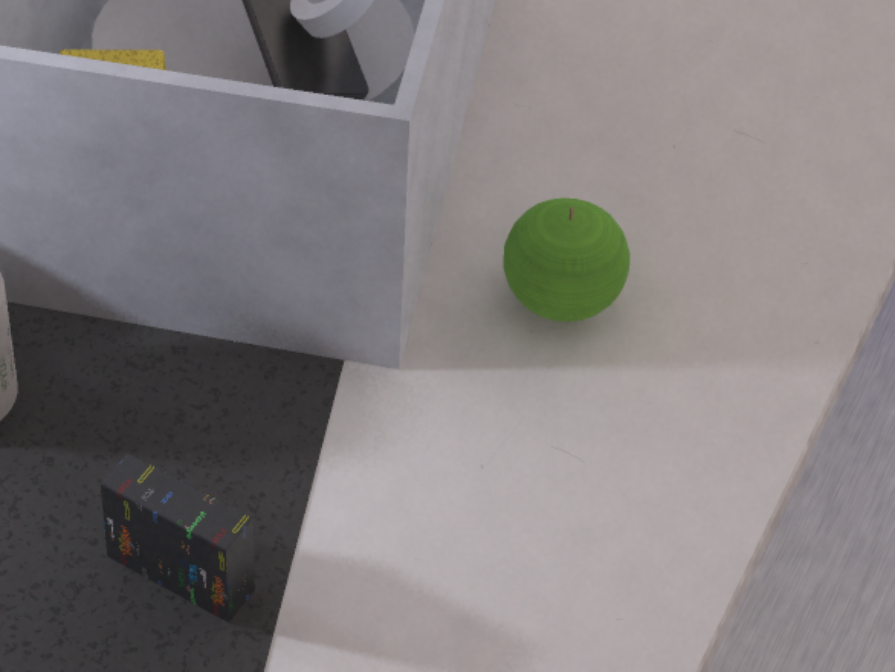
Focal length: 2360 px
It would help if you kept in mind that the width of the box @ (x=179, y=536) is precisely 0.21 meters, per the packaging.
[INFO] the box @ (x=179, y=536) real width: 0.21 meters
